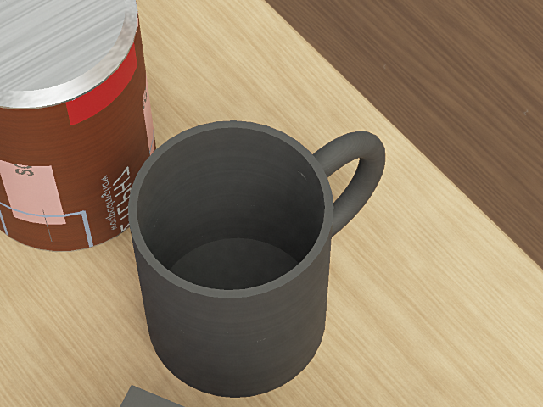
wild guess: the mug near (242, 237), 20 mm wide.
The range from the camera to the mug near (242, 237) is 573 mm.
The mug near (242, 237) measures 77 mm across.
